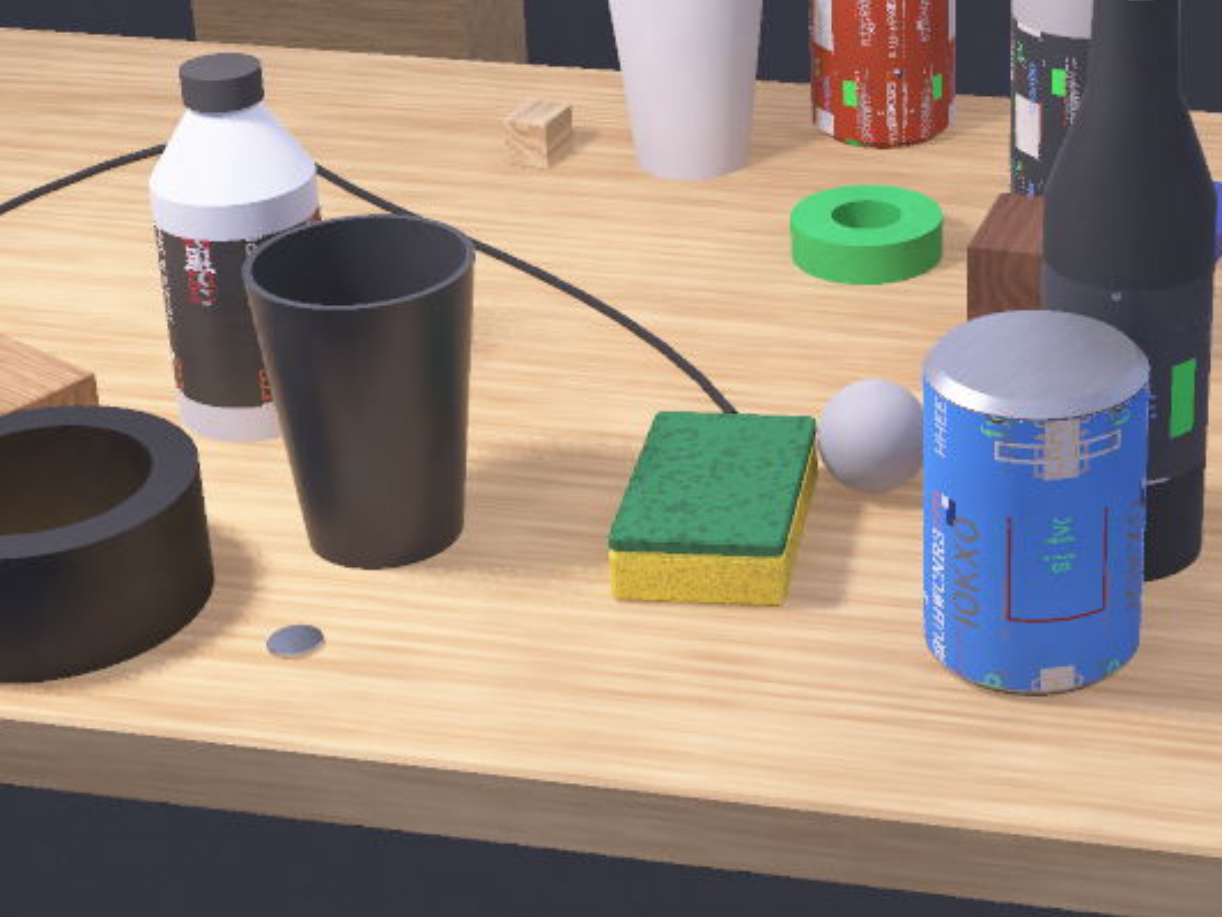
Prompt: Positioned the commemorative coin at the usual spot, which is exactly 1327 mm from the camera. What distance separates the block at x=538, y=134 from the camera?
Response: It's about 1266 mm away.

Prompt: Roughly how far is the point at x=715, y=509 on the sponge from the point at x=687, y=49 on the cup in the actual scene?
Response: approx 356 mm

